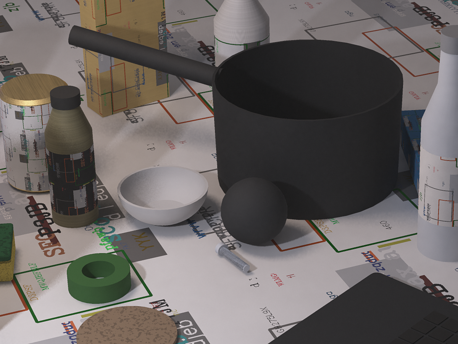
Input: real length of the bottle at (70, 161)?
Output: Approx. 15 centimeters
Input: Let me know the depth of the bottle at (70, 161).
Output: Approx. 155 centimeters
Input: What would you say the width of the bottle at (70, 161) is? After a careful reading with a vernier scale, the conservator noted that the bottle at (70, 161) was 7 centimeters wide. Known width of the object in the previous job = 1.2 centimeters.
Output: 7 centimeters
